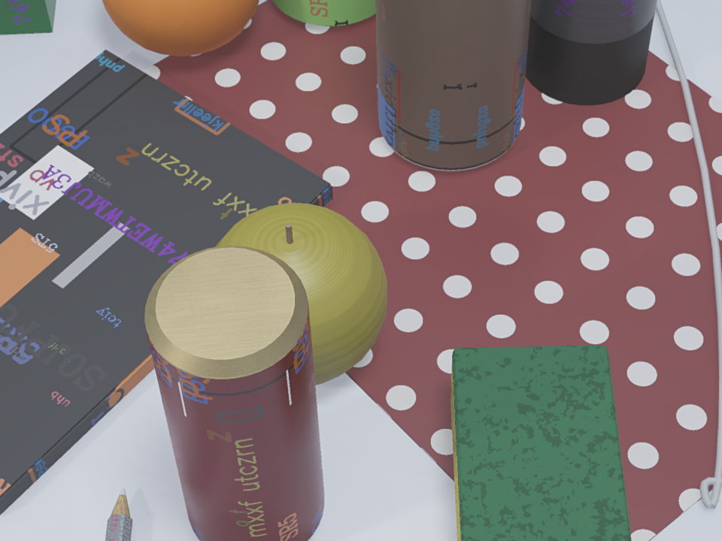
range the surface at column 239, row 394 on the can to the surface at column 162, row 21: 10.7 in.
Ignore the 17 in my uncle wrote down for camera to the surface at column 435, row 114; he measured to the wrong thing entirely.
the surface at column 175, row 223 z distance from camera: 27.2 in.
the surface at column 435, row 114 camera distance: 27 in.
